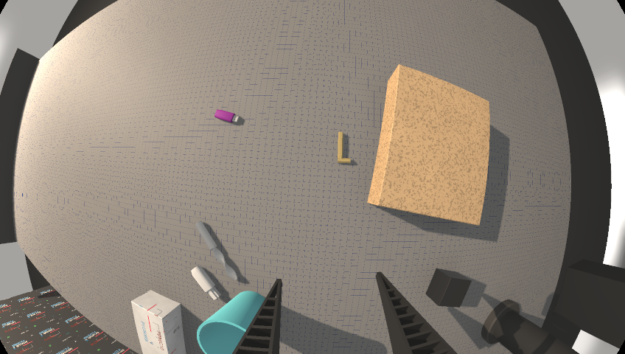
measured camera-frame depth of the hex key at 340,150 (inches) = 10.1
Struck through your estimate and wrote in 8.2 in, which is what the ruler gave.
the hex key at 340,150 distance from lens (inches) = 8.2
